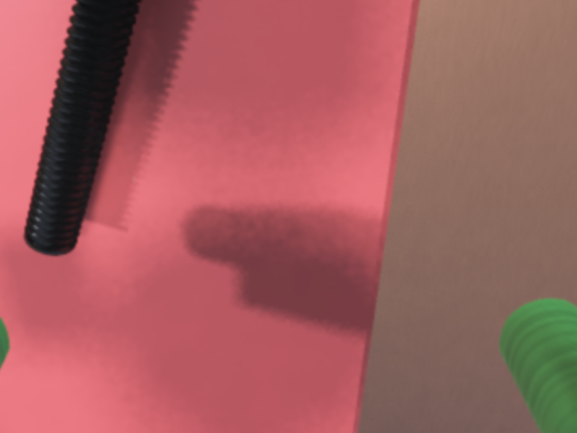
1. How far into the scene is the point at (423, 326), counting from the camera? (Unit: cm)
128.2cm
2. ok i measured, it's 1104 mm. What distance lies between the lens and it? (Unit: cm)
110.4cm
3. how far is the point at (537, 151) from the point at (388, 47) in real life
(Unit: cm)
89.9cm
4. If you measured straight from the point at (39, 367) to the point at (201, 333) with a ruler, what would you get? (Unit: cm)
4.2cm
